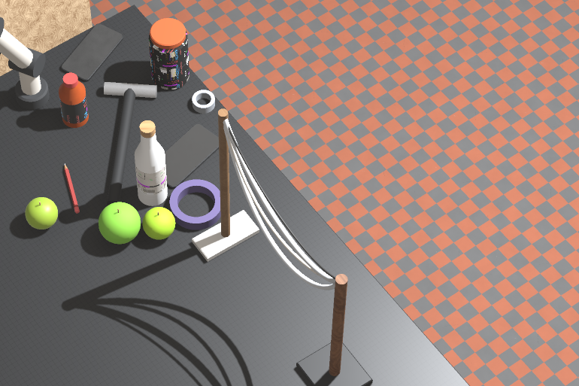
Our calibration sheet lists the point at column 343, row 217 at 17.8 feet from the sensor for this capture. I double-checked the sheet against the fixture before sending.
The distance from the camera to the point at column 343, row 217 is 17.8 feet.
